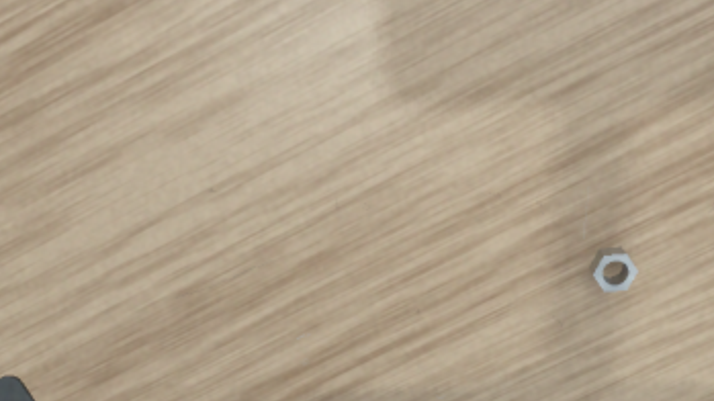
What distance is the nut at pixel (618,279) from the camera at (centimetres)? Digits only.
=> 15.2
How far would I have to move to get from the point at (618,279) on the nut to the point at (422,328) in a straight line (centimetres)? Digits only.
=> 5.2
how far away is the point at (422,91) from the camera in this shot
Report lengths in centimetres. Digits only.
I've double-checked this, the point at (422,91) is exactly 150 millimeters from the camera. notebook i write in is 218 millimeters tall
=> 15
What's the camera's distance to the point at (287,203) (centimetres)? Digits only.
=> 16.3
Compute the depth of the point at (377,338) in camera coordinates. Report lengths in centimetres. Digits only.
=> 17.1
